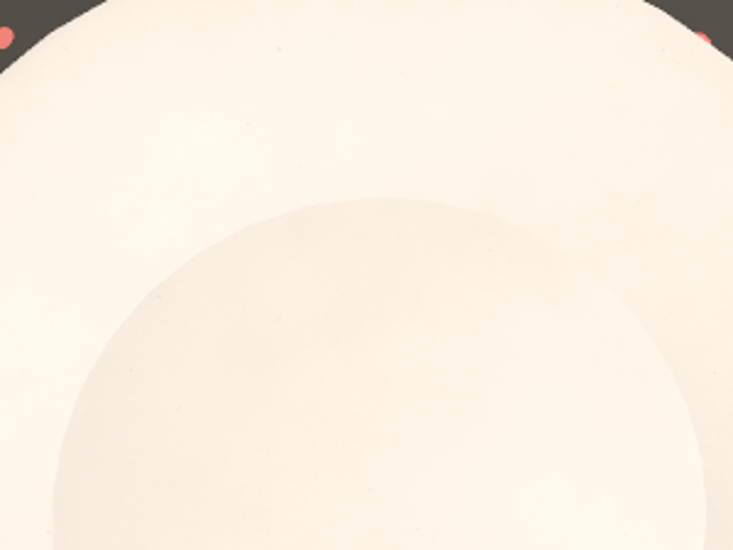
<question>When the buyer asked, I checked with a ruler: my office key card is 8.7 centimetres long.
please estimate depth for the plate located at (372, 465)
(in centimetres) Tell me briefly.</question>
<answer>Around 16.9 centimetres.</answer>
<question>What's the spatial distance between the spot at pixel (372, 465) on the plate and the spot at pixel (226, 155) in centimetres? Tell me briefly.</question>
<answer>7.1 centimetres</answer>
